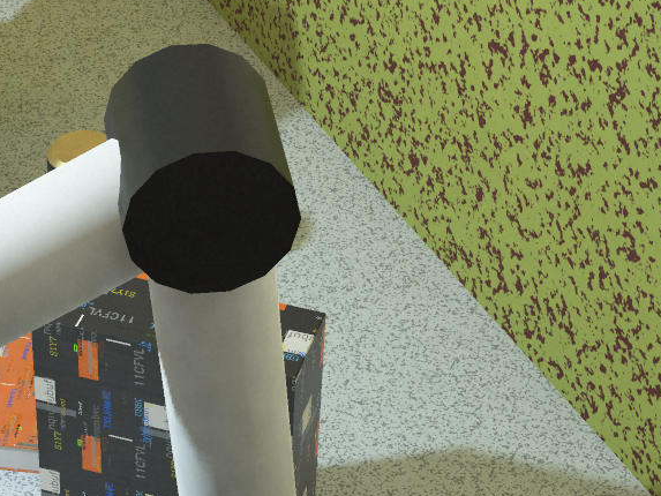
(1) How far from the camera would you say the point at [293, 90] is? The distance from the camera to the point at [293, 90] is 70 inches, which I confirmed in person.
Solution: I'll go with the given 70 inches.
